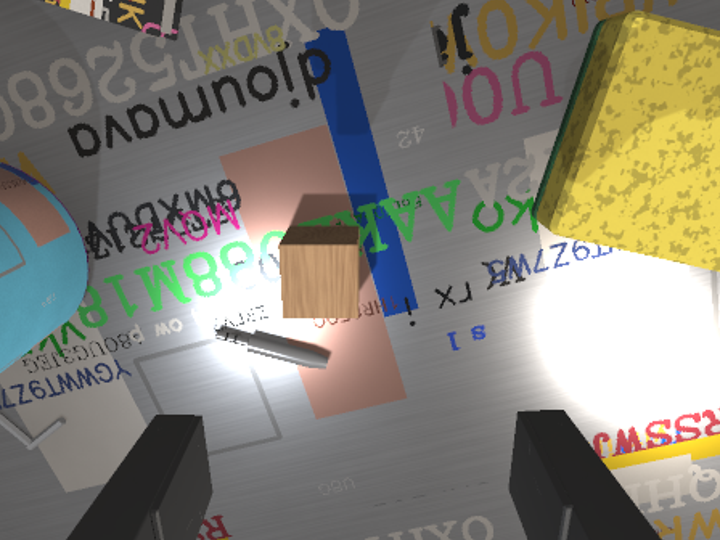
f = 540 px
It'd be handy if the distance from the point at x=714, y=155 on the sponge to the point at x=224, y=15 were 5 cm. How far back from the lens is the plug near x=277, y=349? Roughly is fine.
22 cm, roughly.

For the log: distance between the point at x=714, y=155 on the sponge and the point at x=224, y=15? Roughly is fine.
Estimated: 17 cm.

